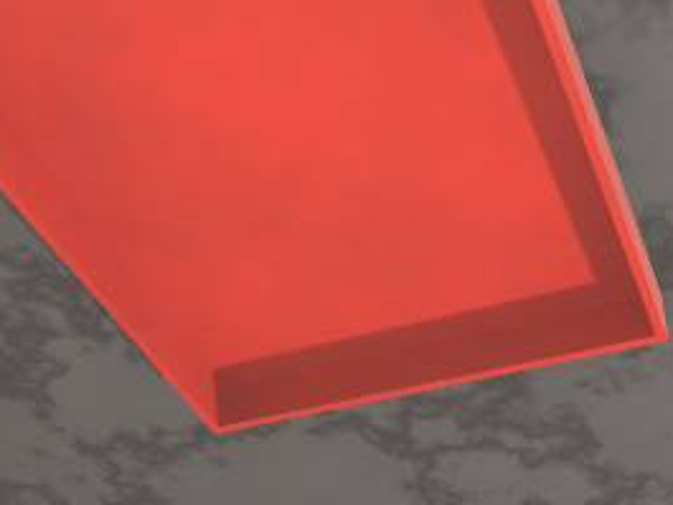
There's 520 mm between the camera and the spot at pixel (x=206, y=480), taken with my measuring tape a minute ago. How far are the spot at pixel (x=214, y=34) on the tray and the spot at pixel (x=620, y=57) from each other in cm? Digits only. 13.6
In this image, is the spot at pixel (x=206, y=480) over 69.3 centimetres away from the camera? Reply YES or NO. NO
